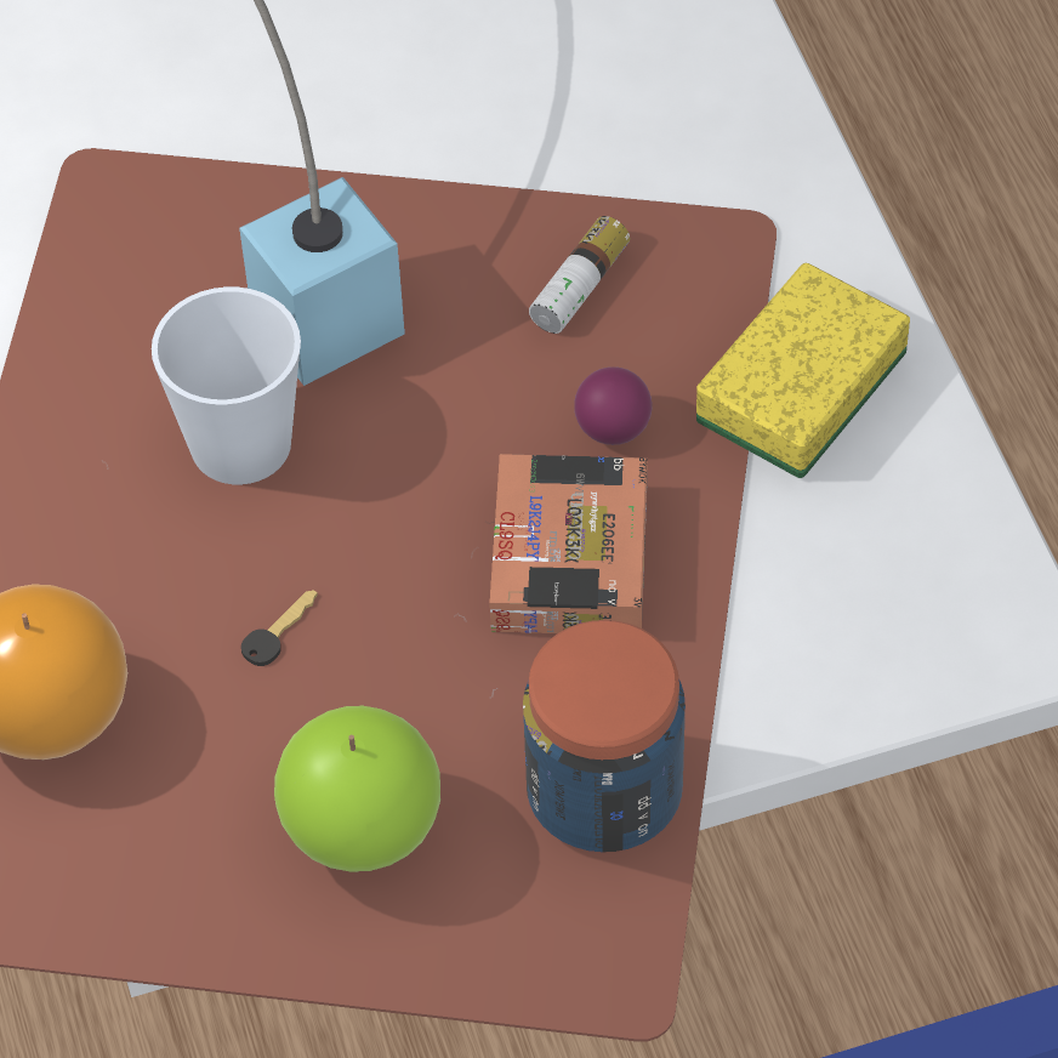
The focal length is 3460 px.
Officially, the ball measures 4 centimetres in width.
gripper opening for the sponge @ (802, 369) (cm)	7
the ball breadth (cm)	4
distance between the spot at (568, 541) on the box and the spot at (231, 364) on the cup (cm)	21
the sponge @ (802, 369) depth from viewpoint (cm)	182
